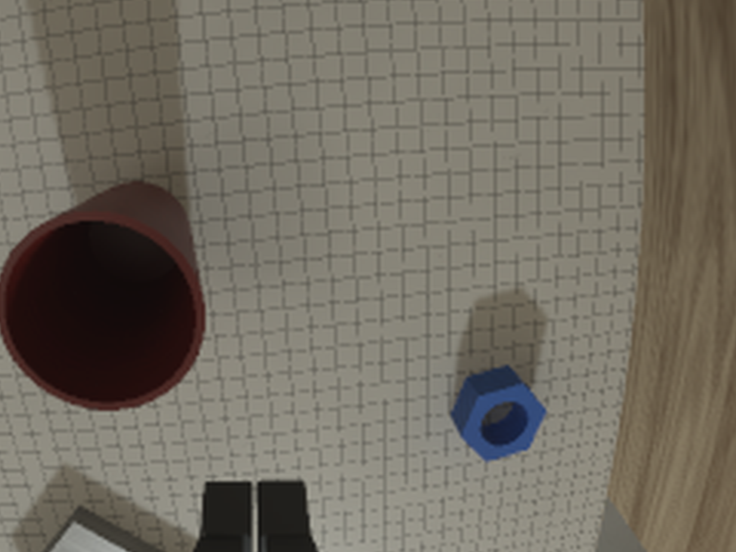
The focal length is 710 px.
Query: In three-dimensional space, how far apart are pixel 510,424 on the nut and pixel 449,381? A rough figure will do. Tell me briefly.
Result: Estimated: 4 cm.
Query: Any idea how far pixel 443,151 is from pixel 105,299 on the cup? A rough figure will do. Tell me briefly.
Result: roughly 16 cm
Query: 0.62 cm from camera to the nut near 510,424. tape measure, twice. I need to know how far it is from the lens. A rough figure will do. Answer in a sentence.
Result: About 35 cm, going by the photo. Is 0.62 cm a typo?
